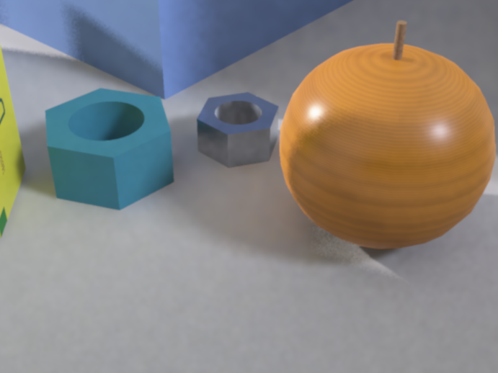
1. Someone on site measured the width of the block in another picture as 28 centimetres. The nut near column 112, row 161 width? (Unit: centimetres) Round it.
4
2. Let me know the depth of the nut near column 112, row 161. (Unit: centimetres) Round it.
22
